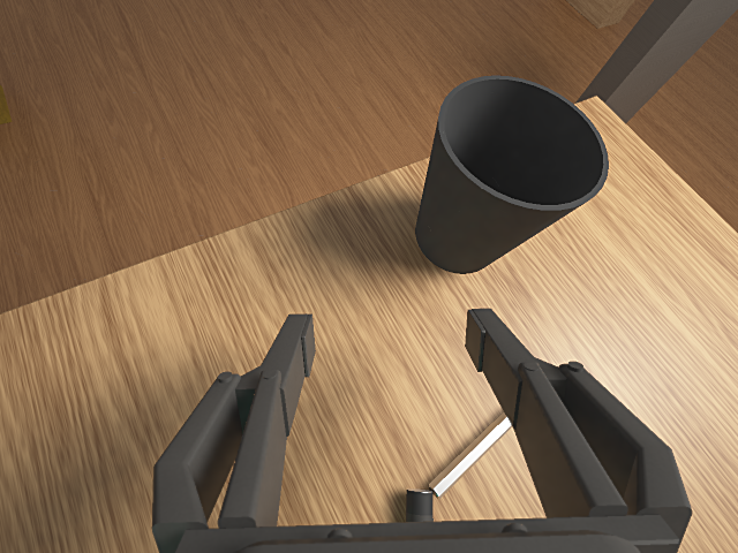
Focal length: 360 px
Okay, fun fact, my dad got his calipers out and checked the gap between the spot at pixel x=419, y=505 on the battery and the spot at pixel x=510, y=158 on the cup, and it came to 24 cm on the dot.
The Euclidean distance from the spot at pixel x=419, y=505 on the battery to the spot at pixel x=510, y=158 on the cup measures 24 cm.
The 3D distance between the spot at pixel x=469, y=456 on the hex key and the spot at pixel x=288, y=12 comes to 245 cm.
